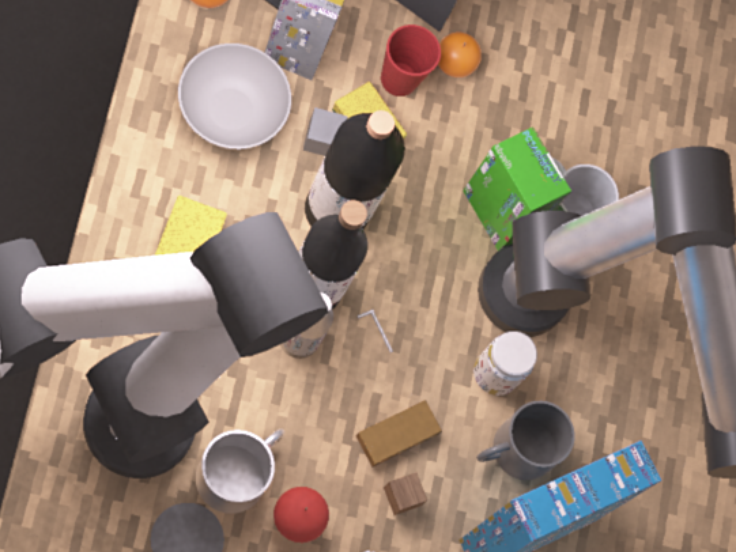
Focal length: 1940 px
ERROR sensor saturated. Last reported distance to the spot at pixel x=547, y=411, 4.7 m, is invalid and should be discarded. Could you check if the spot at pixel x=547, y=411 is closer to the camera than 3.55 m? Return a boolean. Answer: True
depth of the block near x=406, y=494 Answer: 2.43 m
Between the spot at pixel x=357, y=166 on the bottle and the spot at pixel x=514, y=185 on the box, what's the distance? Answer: 0.23 m
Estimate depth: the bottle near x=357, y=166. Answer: 2.33 m
